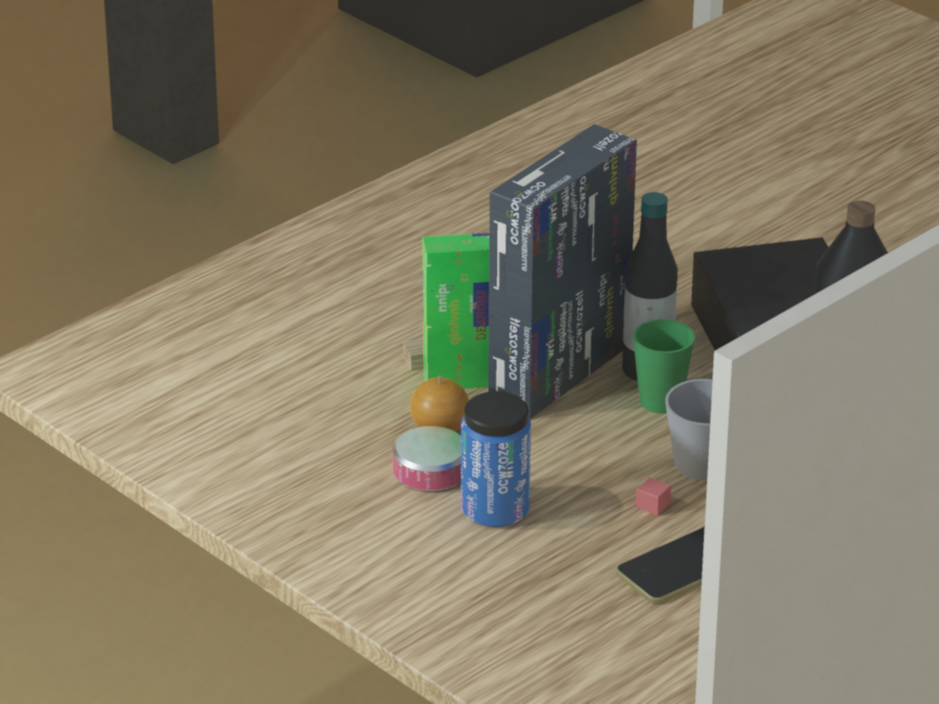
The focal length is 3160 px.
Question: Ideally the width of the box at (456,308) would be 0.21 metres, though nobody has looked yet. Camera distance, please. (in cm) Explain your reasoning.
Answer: Physical size: about 7.5 cm
Edges: (423, 310), (488, 310)
Size in the image = 488 - 423 = 65 px
Distance from the camera = focal length * physical size / size in the image = 3160 * 7.5 / 65 = 364.6 cm
